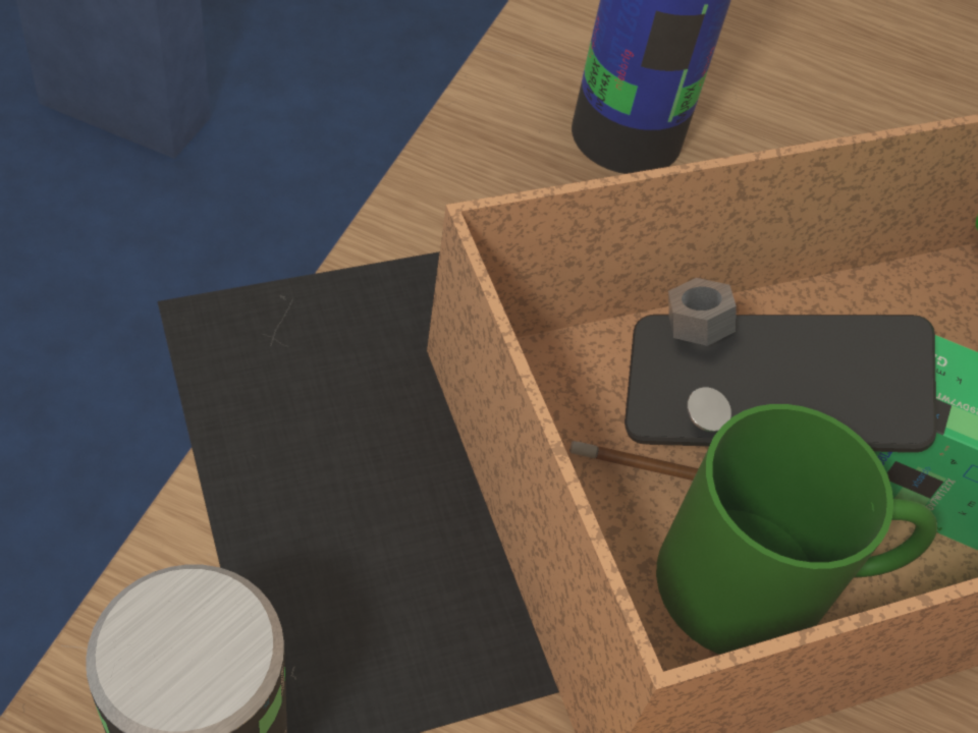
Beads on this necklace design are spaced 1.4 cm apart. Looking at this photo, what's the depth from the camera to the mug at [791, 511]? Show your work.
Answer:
Physical span: about 12.9 cm
Edge pixels: (678, 626), (868, 446)
Span in the image = sqrt((868 - 678)^2 + (626 - 446)^2) = 262 px
Focal length: about 1240 px
Depth = focal length * physical span / span in the image = 1240 * 12.9 / 262 = 61.1 cm
